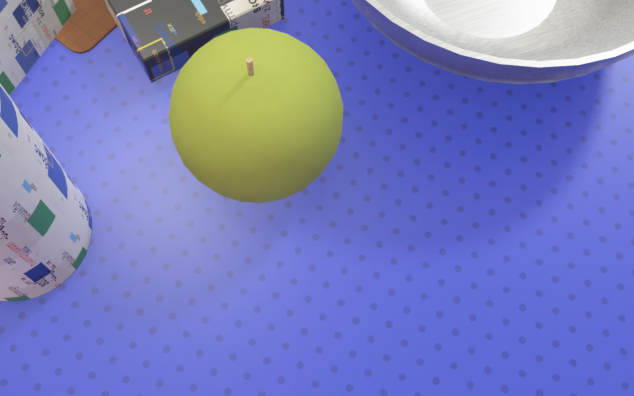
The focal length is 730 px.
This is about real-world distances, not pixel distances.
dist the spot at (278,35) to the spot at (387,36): 5.7 cm
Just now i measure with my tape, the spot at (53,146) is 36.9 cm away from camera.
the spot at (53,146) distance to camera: 36.9 cm
